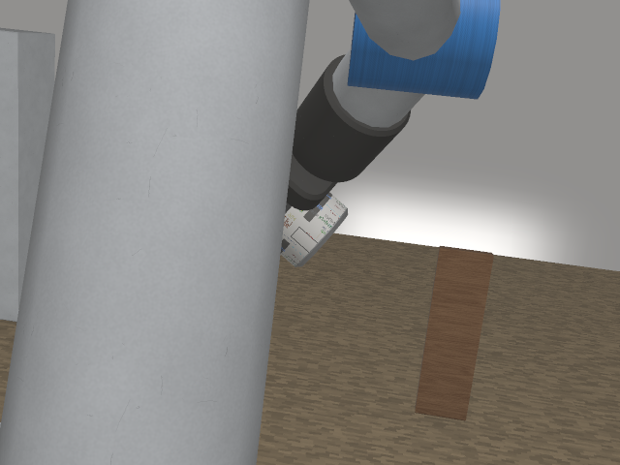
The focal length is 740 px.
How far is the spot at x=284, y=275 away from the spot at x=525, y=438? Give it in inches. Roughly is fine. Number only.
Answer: 66
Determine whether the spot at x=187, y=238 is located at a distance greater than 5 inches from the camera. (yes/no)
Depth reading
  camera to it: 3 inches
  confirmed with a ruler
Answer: No
